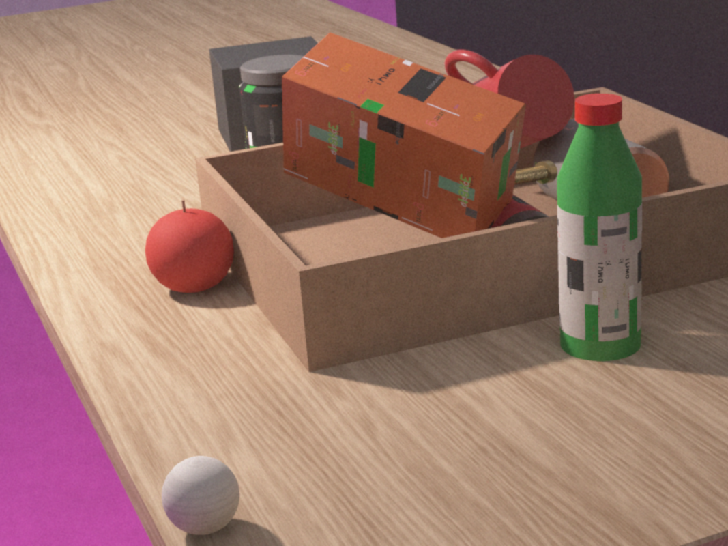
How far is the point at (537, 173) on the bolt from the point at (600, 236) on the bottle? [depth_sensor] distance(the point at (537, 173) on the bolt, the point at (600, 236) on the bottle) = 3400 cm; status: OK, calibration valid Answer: I think there's been a mix-up: it looks like 24 cm, not 3400 cm.
